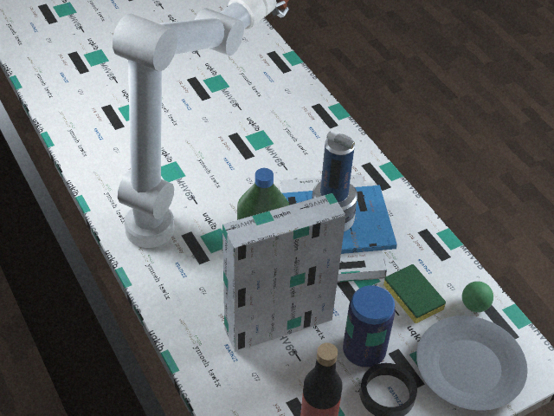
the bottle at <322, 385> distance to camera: 1.39 meters.
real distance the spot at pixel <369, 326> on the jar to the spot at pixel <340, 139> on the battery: 0.33 meters.
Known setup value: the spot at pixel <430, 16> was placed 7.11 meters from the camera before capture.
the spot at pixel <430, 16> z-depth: 7.11 meters.
